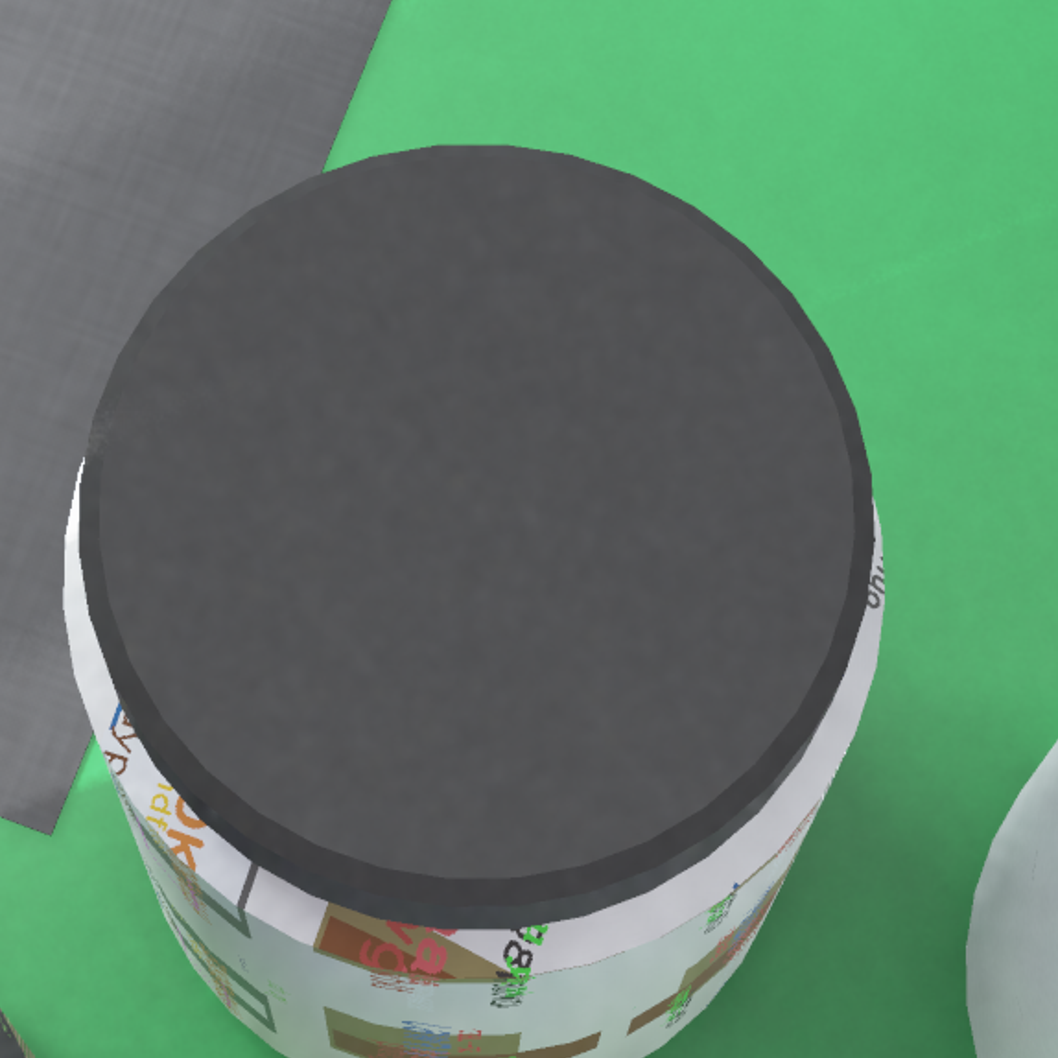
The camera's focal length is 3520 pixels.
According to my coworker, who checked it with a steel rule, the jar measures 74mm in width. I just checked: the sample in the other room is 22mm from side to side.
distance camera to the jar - 305mm
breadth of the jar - 74mm
